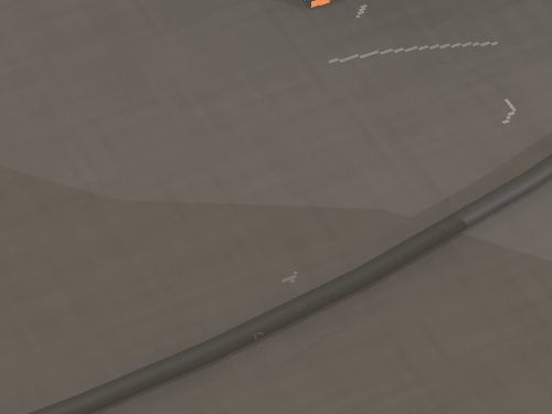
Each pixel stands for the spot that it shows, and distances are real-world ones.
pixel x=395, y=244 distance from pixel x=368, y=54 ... 4 cm
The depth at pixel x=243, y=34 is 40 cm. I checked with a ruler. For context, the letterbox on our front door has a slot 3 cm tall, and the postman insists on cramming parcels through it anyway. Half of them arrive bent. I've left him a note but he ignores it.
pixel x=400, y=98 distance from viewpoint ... 39 cm
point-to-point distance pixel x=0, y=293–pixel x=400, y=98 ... 8 cm
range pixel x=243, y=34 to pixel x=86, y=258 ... 6 cm
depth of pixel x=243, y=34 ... 40 cm
